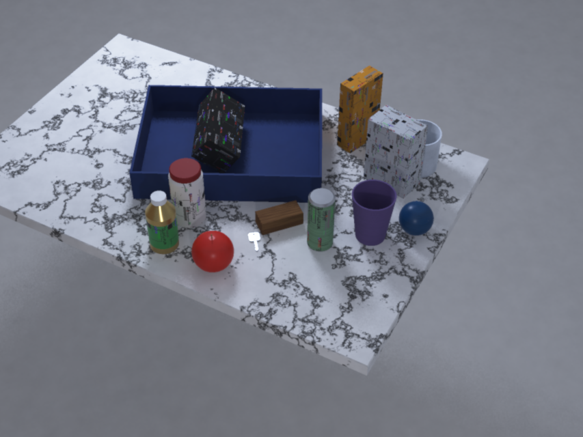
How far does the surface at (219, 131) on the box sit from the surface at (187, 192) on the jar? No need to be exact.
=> About 0.2 meters apart.
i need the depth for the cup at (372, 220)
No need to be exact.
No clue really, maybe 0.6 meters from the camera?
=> The depth is 1.8 meters.
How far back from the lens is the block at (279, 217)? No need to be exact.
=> Roughly 1.9 meters from the viewpoint.
